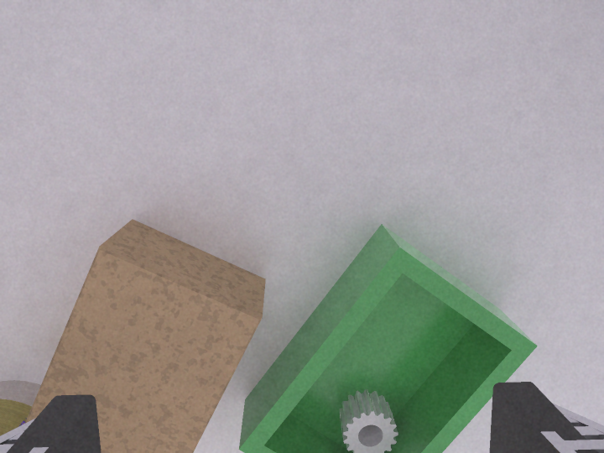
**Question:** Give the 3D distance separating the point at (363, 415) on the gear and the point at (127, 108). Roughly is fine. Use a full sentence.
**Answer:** Measured point to point, the point at (363, 415) on the gear and the point at (127, 108) are 6 inches apart.

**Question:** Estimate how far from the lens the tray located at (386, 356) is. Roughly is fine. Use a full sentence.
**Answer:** The distance from the camera to the tray located at (386, 356) is 9 inches.

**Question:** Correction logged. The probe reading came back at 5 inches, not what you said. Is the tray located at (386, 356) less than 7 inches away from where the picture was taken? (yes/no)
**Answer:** Yes

